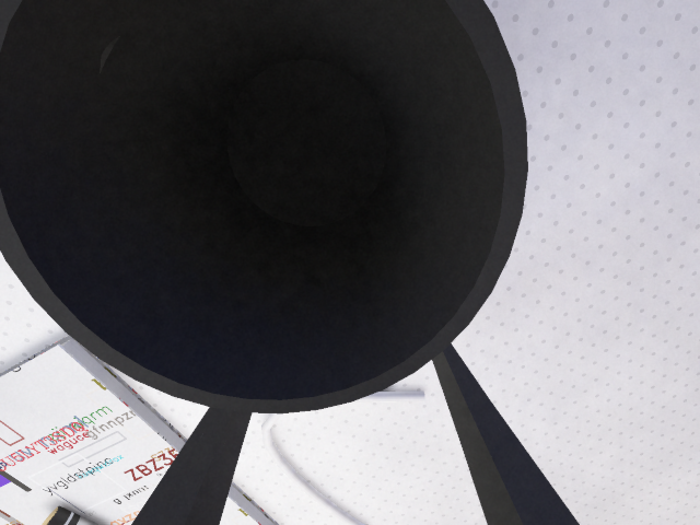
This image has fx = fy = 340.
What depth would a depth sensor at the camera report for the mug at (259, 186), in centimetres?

13.6 cm.

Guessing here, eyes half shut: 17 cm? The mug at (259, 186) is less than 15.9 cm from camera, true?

Yes.

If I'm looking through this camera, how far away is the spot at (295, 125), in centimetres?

12.8 cm.

